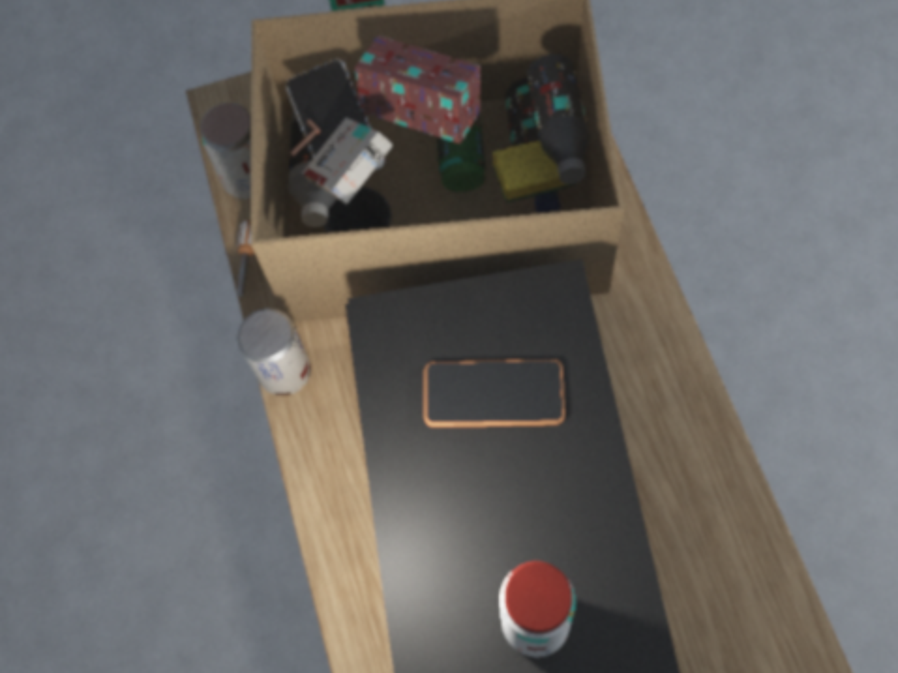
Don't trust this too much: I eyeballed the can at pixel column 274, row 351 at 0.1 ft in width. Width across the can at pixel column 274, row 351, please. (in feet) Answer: 0.2 ft.
